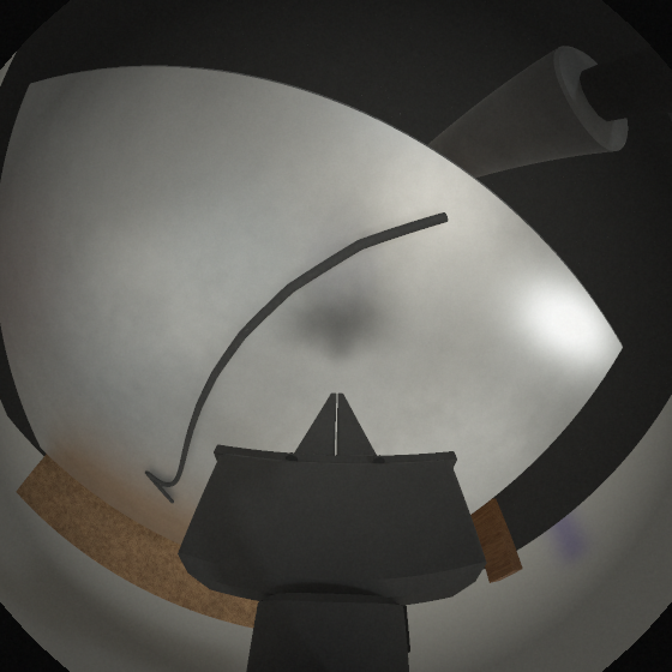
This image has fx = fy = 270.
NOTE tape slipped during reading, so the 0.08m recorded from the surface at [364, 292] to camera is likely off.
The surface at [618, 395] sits 1.29m from the camera.
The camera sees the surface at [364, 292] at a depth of 0.15m.
